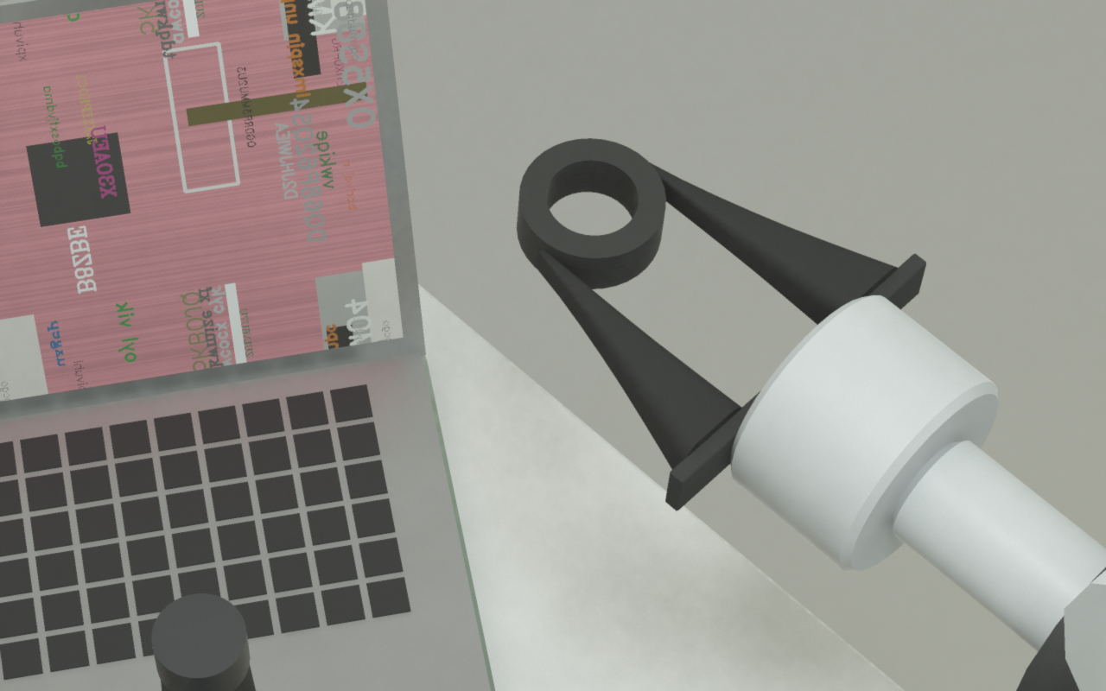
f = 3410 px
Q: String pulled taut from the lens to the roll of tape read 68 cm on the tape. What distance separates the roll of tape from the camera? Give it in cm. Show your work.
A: Distance = 68.0 cm (as stated)
So the depth is 68.0 cm.
